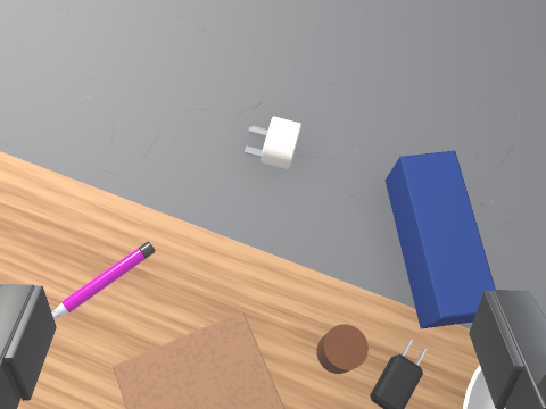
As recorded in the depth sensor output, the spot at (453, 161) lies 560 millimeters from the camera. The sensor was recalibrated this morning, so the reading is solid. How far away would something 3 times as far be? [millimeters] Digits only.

1680

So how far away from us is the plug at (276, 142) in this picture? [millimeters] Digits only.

582

